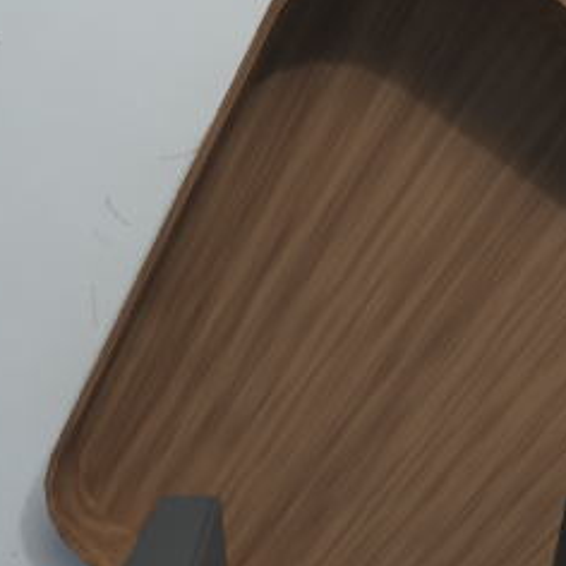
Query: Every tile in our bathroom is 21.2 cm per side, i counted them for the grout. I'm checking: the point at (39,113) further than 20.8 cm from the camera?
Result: no
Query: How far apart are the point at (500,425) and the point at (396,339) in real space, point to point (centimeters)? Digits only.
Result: 4.4
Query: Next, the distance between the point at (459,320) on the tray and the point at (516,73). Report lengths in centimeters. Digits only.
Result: 6.1
